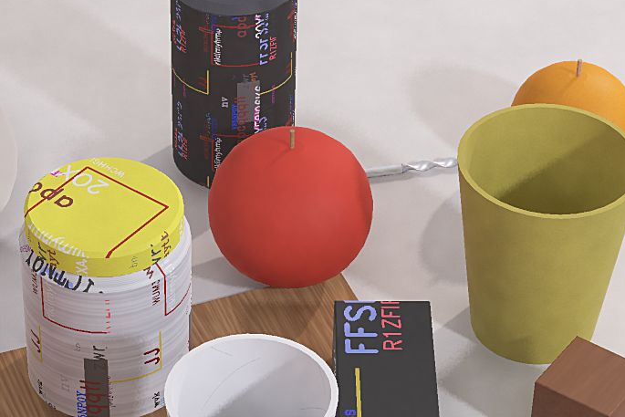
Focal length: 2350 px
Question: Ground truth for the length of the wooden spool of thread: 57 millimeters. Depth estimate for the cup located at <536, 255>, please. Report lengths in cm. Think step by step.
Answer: Actual span ≈ 12.8 cm
Endpoints: (491, 351), (567, 106)
Span in pixels = √((567 − 491)² + (351 − 106)²) = 257 px
Depth = focal length × actual span ÷ span in pixels = 2350 × 12.8 ÷ 257 = 117.0 cm
